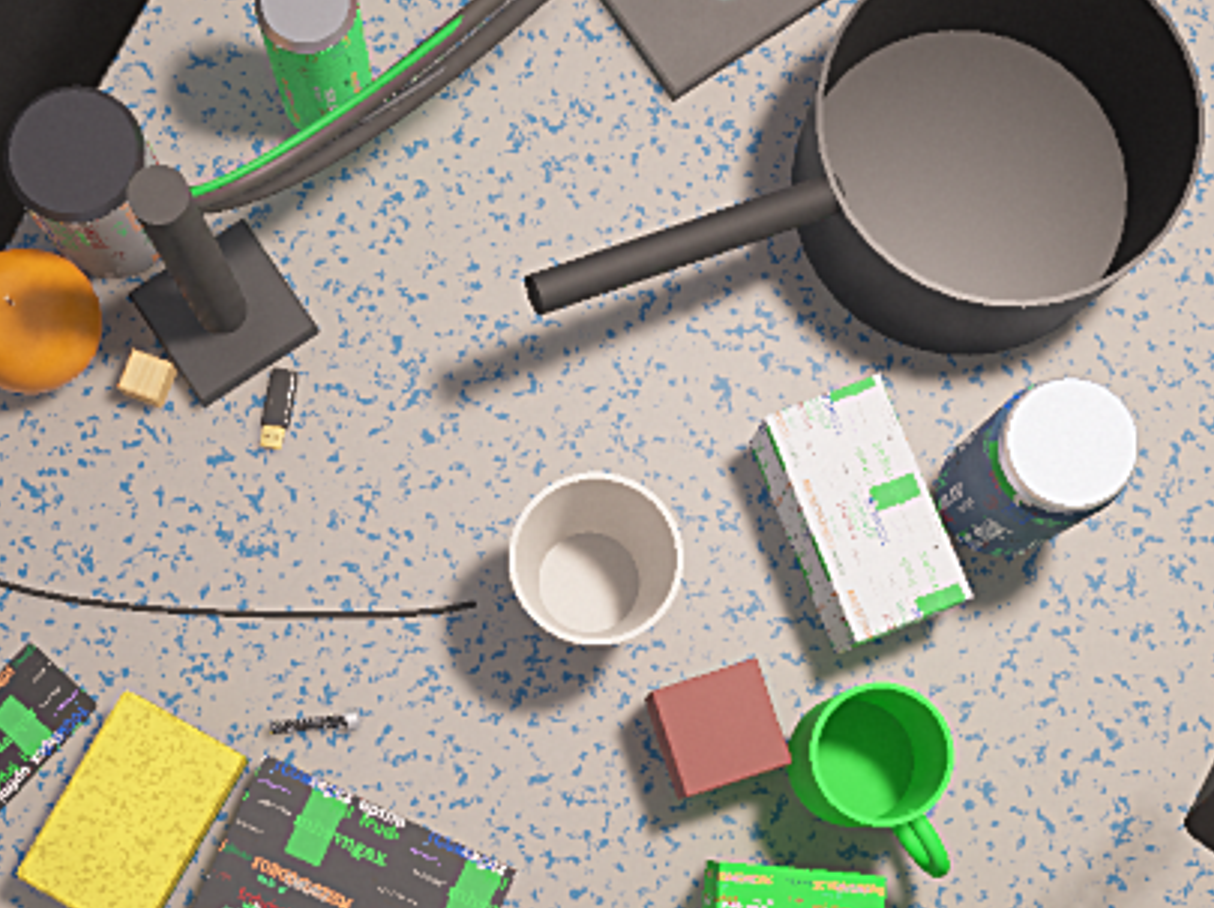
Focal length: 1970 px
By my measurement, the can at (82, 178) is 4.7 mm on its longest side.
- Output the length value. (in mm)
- I think there's been a mix-up: it looks like 114 mm, not 4.7 mm.
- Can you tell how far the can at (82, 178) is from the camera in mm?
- 1015 mm
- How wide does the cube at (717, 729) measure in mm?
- 61 mm
